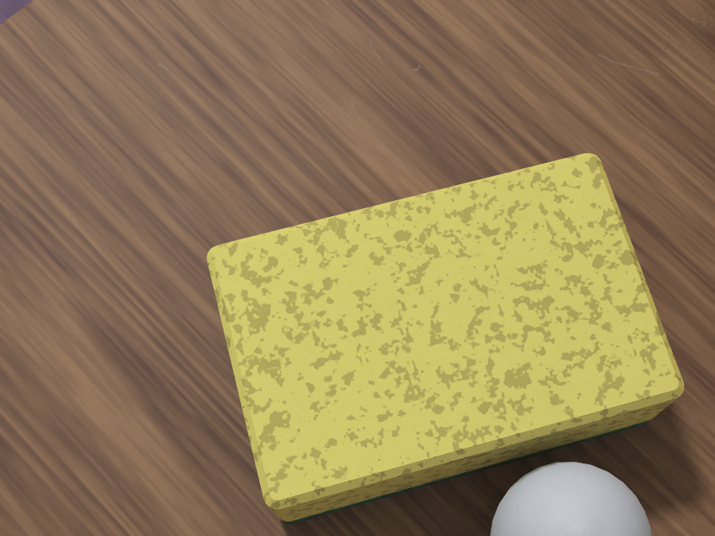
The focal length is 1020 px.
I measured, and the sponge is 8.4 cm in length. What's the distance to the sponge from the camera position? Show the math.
Physical size = 8.4 cm (your figure)
Endpoints: (238, 388), (647, 285)
Apparent size = sqrt((647 - 238)**2 + (388 - 285)**2) = 422 px
Distance = focal length * physical size / apparent size = 1020 * 8.4 / 422 = 20.3 cm
